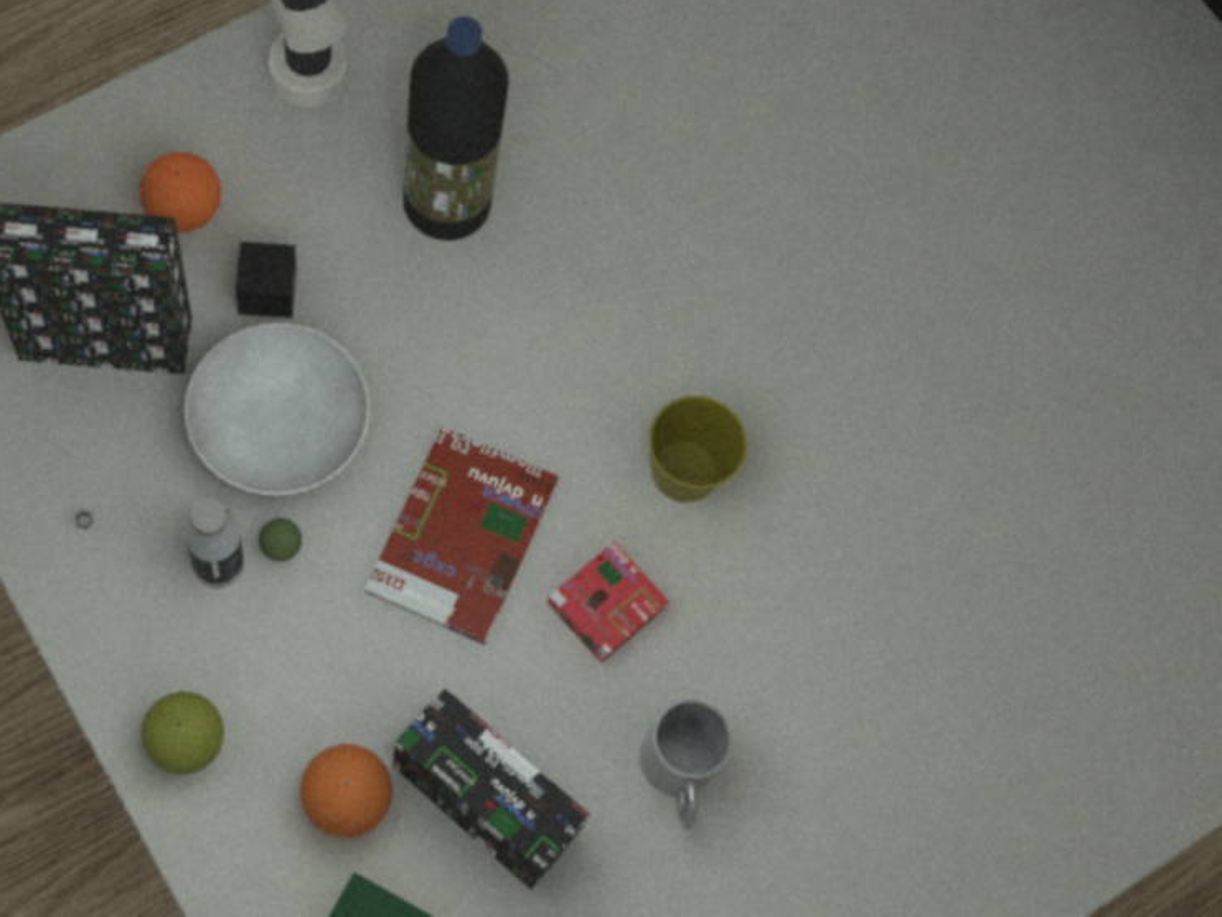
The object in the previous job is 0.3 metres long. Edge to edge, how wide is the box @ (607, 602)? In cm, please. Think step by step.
Distance from the camera ≈ 182.0 cm
Edge pixels: (574, 631), (641, 572)
Size in the image = √((641 - 574)² + (631 - 572)²) = 89 px
Focal length ≈ 2010 px
Physical size = distance from the camera · size in the image / focal length = 182.0 · 89 / 2010 = 8.1 cm
